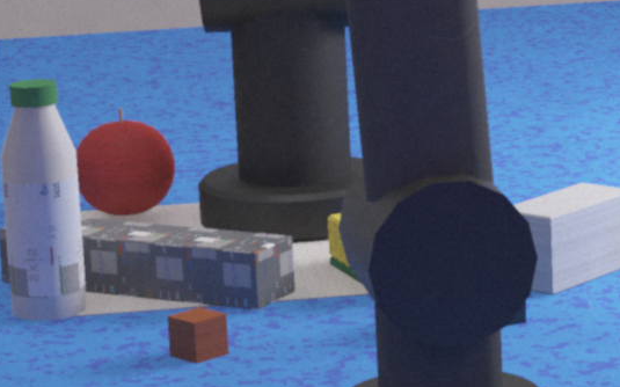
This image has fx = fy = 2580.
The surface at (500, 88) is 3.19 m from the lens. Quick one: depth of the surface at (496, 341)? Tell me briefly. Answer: 1.79 m from the camera.
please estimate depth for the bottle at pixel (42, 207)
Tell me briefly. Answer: The depth is 2.22 m.
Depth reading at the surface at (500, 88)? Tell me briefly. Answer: That's 3.19 m.
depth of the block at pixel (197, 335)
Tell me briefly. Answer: 2.09 m from the camera.
